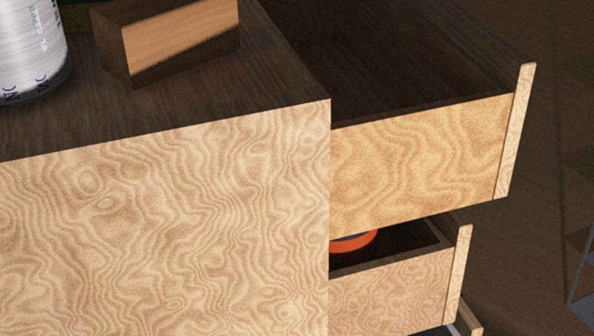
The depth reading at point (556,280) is 211.1 cm.
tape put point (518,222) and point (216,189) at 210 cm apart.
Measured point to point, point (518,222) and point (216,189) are 210 cm apart.
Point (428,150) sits 46.8 cm from the camera.
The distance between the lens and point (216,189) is 39 cm.
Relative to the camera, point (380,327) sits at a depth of 57.1 cm.
